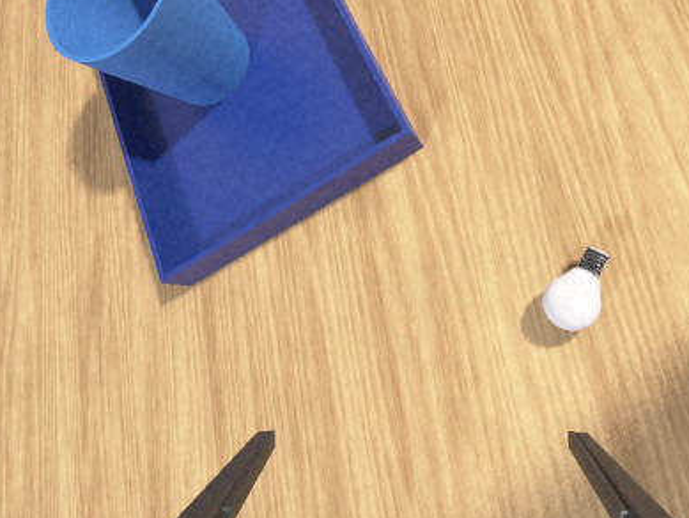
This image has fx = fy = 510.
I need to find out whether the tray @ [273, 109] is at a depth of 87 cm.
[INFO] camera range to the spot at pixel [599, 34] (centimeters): 25
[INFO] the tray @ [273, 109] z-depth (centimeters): 33
